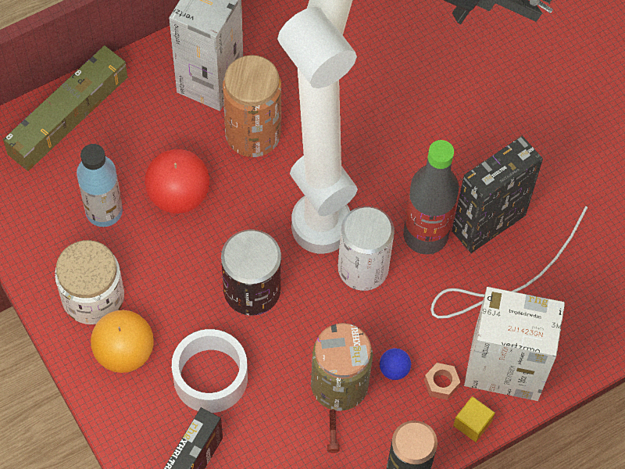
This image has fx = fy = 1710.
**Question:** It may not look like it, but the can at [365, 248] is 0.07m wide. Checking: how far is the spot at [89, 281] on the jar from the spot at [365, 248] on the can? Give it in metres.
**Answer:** 0.38 m

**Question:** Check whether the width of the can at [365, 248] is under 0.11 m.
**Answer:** yep

